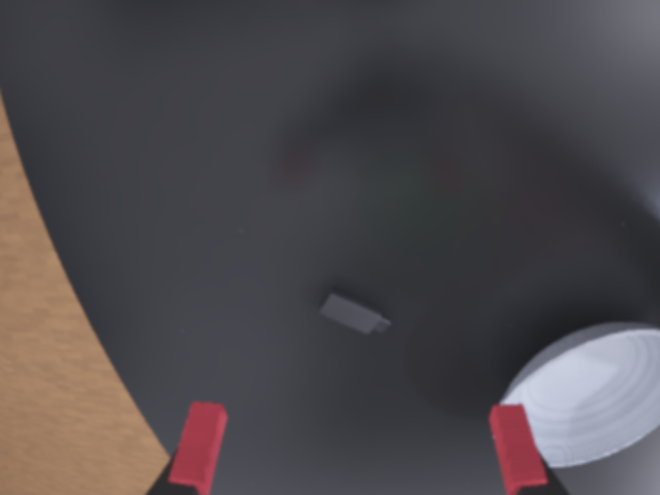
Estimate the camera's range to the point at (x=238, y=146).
Around 0.17m.

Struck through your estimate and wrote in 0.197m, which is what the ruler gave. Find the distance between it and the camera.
You said it's 0.197m.

